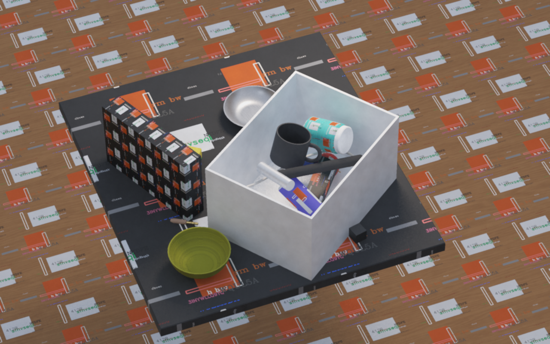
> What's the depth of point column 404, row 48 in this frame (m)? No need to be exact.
Close to 6.8 m.
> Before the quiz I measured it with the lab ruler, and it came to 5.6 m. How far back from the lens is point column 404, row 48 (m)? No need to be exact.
5.6 m from the camera.
